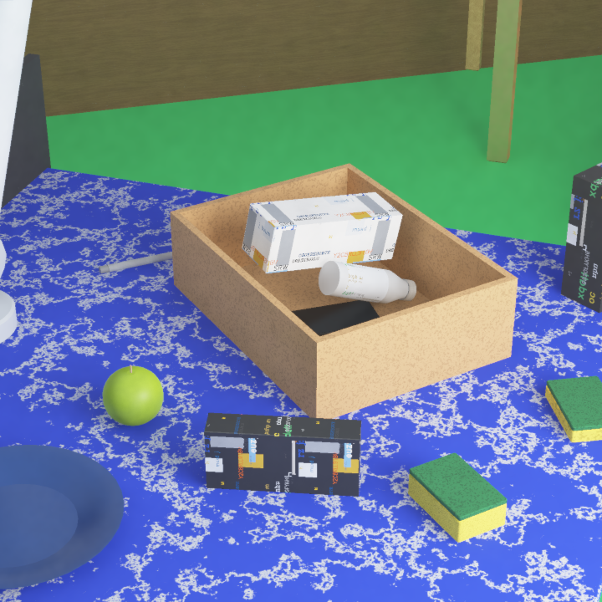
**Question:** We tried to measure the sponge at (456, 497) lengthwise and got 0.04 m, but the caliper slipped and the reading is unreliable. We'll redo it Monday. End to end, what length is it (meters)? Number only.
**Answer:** 0.11

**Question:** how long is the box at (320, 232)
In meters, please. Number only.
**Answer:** 0.22

